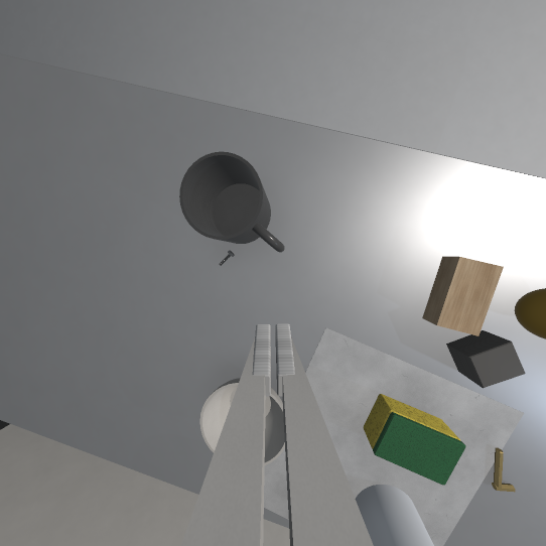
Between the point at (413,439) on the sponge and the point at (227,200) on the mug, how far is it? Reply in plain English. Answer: It comes to 359 mm.
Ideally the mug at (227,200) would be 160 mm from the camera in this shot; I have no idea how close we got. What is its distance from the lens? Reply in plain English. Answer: It's roughly 261 mm from the lens.
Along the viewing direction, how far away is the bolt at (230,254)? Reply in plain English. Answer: Roughly 261 mm.
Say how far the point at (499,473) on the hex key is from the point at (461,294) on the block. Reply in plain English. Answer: Roughly 243 mm in a straight line.
